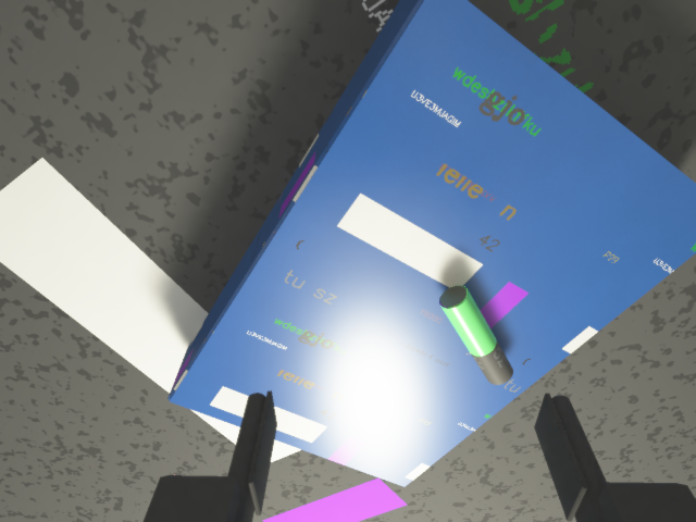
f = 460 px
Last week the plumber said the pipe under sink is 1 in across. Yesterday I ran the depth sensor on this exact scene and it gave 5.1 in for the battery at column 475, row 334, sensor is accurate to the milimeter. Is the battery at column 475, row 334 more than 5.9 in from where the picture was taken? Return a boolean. False
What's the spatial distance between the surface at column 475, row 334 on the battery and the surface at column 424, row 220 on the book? 1.4 in.
